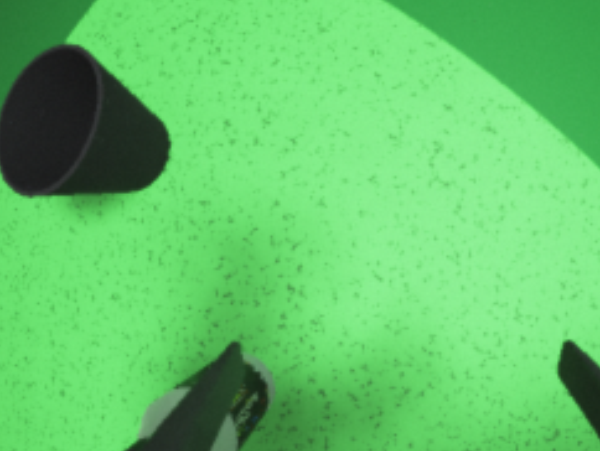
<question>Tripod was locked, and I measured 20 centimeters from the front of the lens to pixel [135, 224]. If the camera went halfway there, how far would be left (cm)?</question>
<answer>That comes to 10 cm.</answer>
